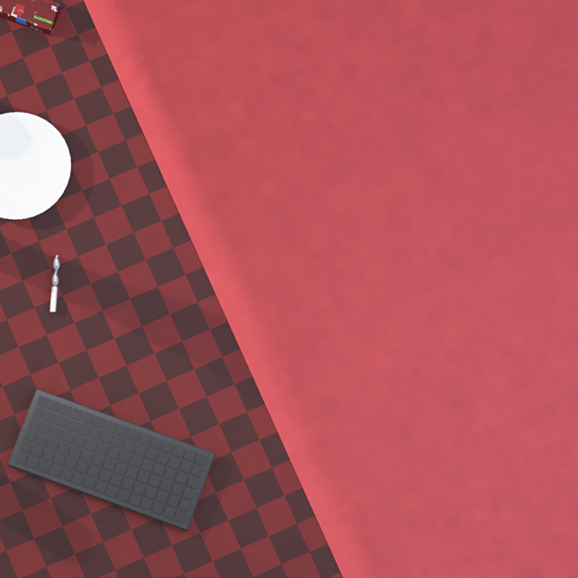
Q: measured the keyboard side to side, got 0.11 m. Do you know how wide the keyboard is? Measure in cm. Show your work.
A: Real size: about 11.0 cm, as given
So the width is 11.0 cm.
